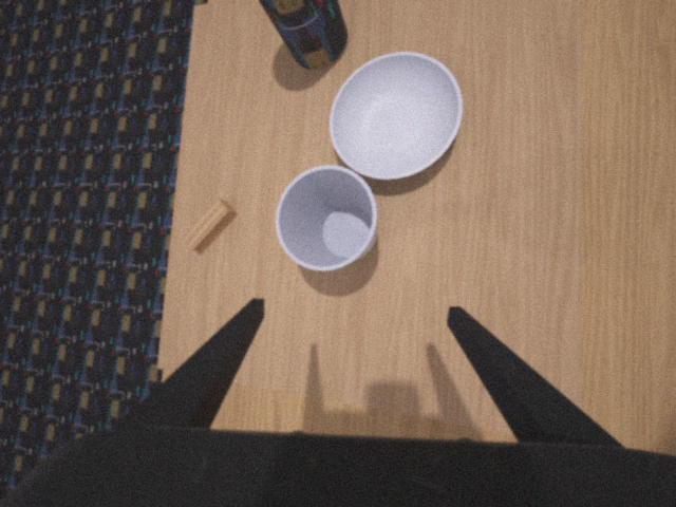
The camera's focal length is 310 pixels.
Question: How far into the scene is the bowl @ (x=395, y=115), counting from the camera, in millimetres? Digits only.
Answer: 311

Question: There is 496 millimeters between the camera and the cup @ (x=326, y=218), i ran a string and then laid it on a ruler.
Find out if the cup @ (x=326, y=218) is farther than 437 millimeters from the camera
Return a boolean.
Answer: true

